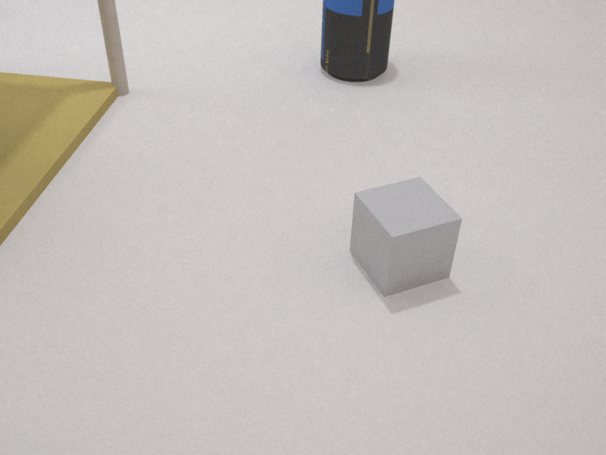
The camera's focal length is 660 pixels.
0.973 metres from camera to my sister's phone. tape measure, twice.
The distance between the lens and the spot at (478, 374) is 0.365 metres.
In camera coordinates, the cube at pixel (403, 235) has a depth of 0.384 metres.
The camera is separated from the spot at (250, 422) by 0.337 metres.
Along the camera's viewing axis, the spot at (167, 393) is 0.35 metres out.
